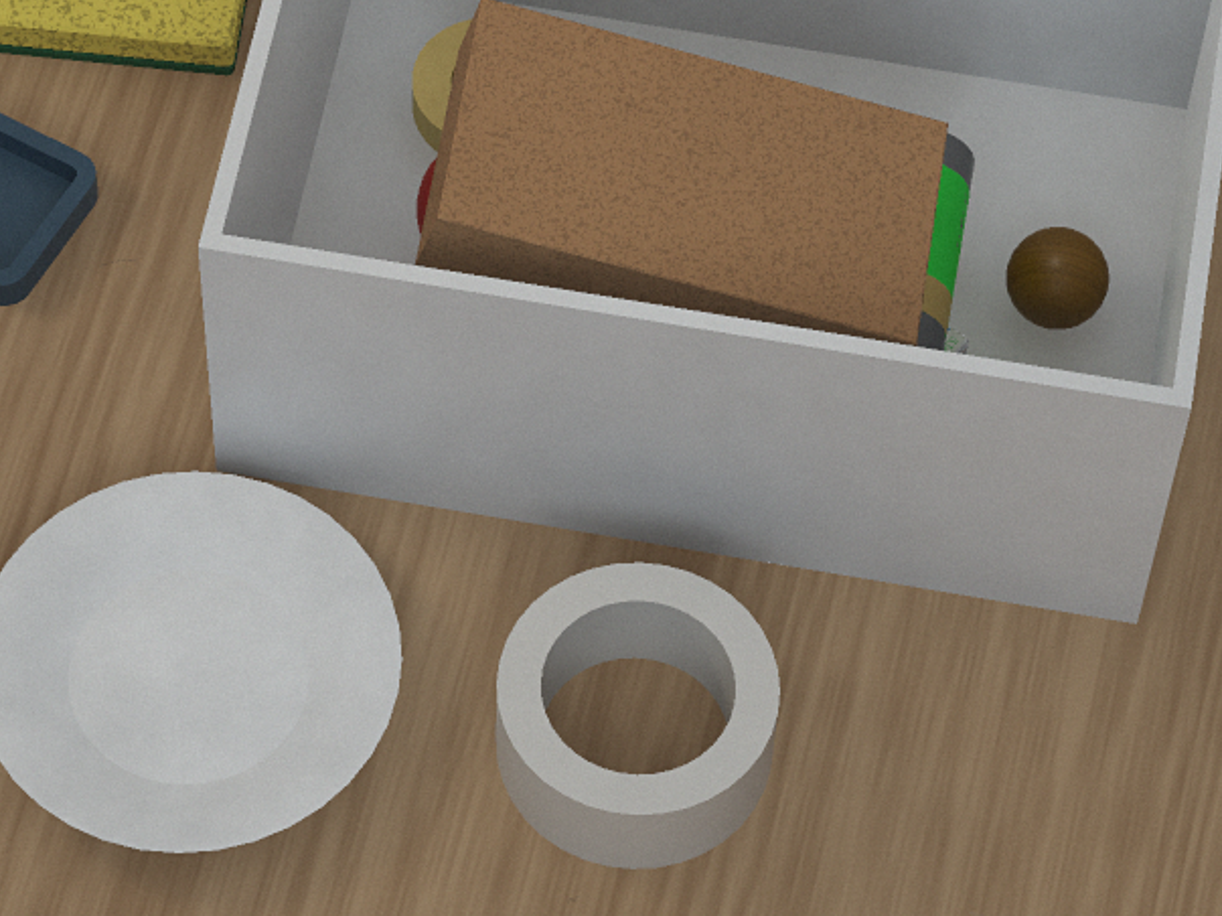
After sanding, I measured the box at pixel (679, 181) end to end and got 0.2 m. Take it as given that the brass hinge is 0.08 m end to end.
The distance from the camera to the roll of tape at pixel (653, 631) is 1.94 m.
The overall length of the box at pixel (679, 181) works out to 0.2 m.
